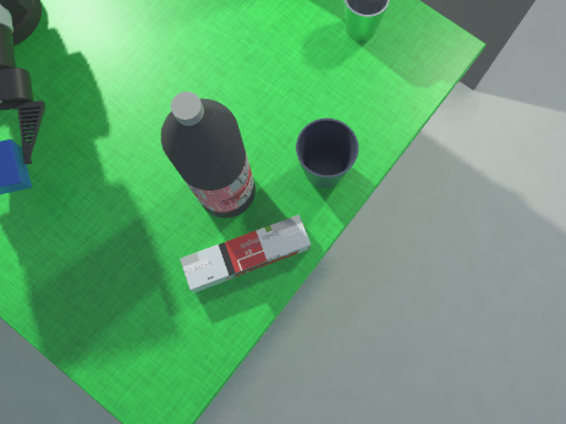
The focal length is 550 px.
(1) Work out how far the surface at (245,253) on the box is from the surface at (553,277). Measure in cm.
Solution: 111.6 centimetres
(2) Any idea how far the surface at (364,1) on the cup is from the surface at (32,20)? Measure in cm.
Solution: 53.5 centimetres
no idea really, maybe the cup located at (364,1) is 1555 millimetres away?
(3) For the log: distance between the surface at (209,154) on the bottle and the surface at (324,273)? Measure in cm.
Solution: 100.9 centimetres
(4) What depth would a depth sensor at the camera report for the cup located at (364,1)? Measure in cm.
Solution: 87.6 centimetres
